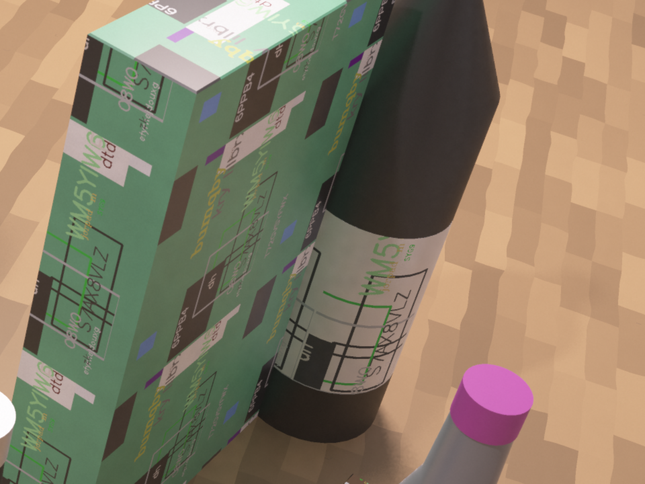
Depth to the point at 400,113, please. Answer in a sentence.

The camera is separated from the point at 400,113 by 78.9 cm.

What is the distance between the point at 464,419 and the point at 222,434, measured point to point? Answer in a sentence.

The 3D distance between the point at 464,419 and the point at 222,434 comes to 27.9 cm.

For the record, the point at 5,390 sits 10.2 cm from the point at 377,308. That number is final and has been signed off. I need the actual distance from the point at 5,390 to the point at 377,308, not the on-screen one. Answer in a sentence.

A straight line from the point at 5,390 to the point at 377,308 would be 10.2 cm long.

